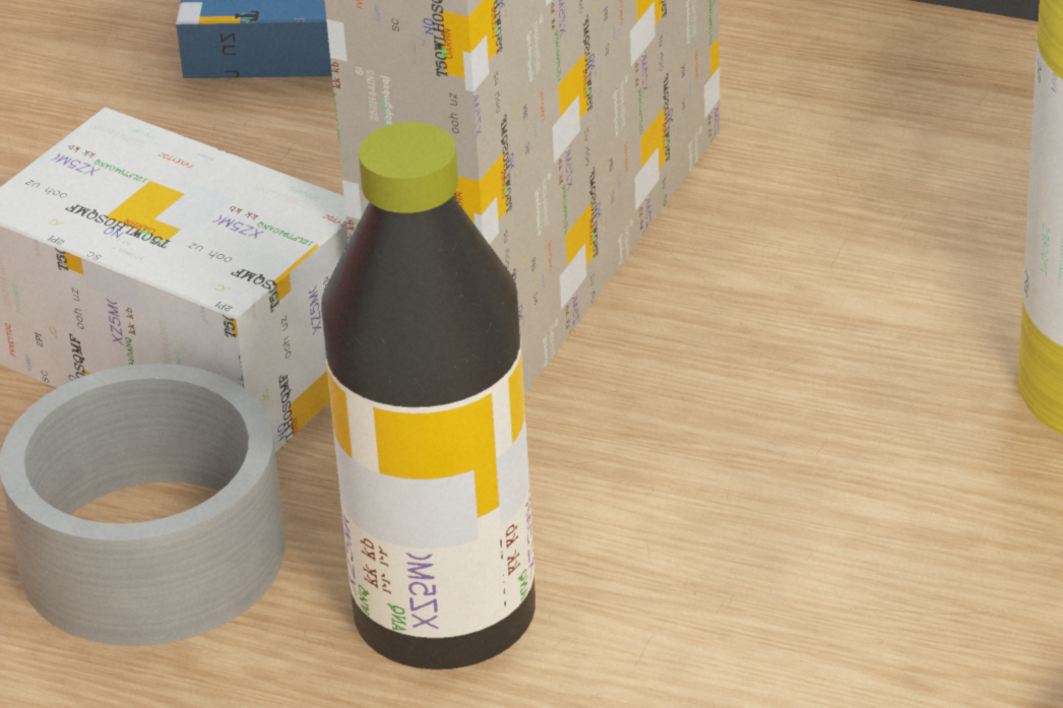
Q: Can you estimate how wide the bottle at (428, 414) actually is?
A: Probably around 6.2 centimeters.
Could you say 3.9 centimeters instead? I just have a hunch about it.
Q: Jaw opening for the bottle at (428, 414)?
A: Around 6.2 centimeters across.
